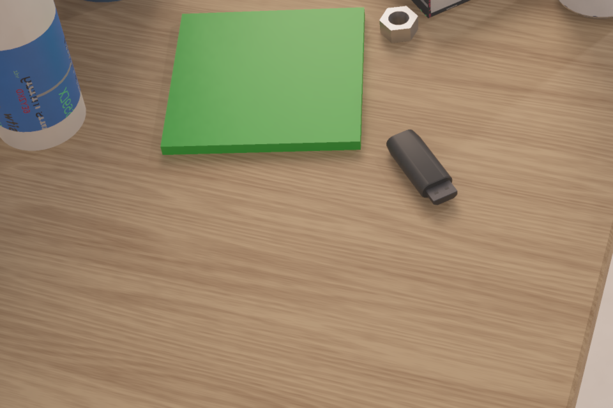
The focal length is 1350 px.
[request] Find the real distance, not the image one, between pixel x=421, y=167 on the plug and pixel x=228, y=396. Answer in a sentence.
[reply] The distance is about 6.3 inches.
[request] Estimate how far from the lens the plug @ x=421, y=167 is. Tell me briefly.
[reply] Around 27.6 inches.
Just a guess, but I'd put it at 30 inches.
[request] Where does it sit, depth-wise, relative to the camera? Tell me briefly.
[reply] 27.6 inches.
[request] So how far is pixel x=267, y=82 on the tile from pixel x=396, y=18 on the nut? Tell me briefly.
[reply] About 3.5 inches, straight-line.
